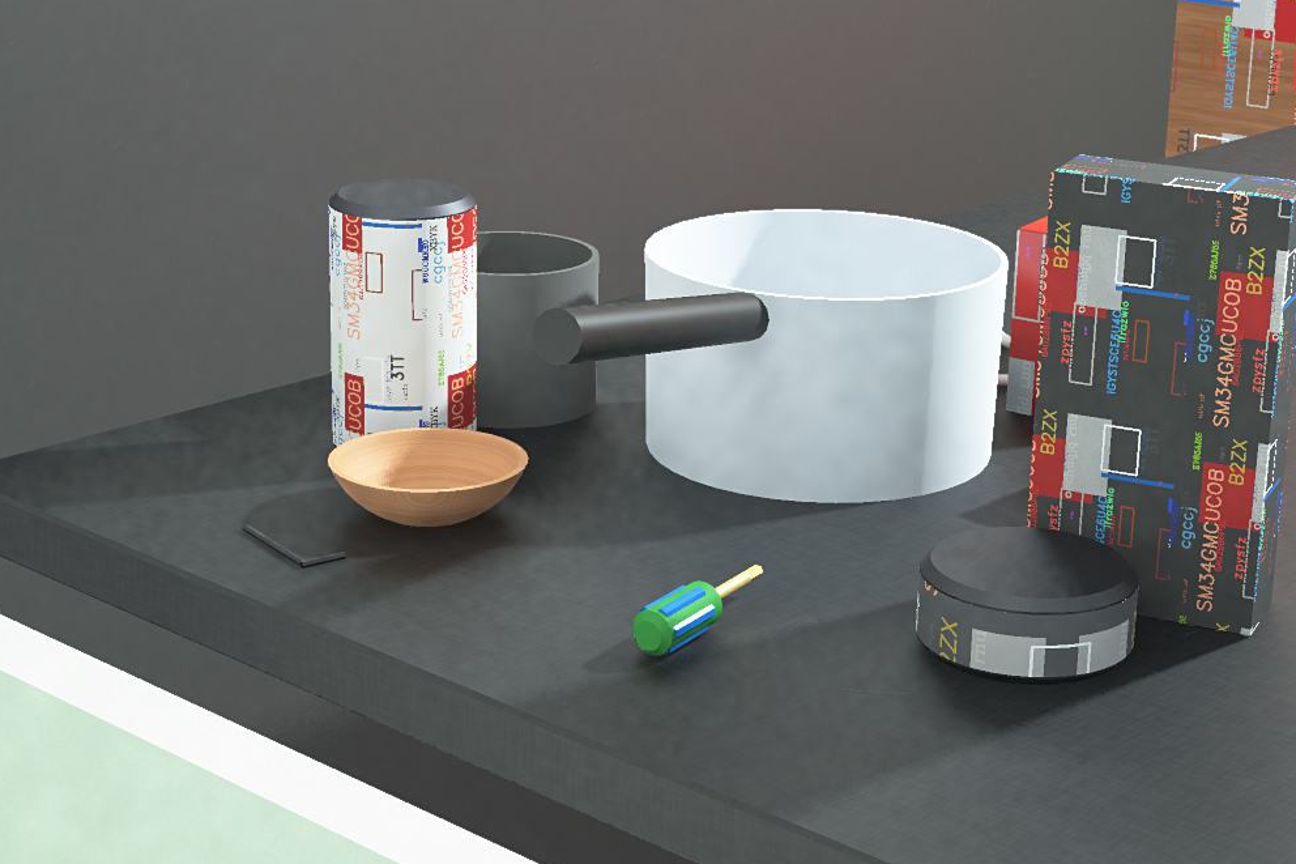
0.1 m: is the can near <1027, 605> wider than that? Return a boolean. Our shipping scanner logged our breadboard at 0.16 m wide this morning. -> false
